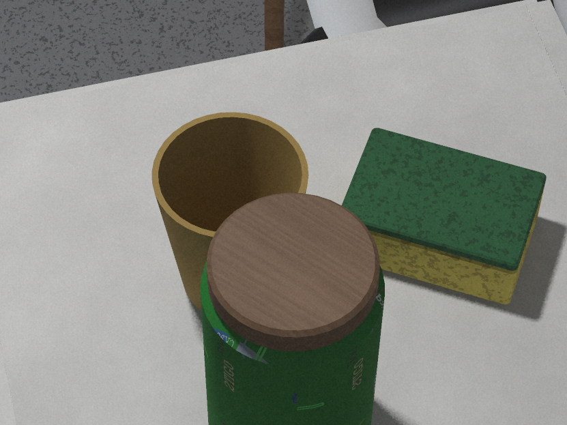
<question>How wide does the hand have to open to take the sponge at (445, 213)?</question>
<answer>That'd be about 9.2 cm.</answer>
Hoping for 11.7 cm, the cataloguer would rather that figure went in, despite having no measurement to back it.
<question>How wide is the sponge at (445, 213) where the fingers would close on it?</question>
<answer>It measures about 9.2 cm.</answer>
